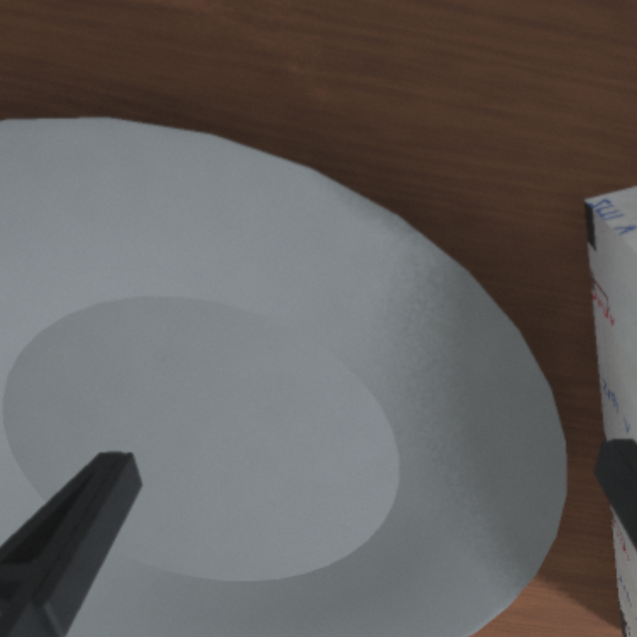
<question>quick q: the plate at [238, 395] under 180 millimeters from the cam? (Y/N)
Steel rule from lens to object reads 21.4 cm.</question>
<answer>N</answer>
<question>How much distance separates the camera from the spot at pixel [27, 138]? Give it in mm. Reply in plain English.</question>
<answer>The camera is 145 millimeters from the spot at pixel [27, 138].</answer>
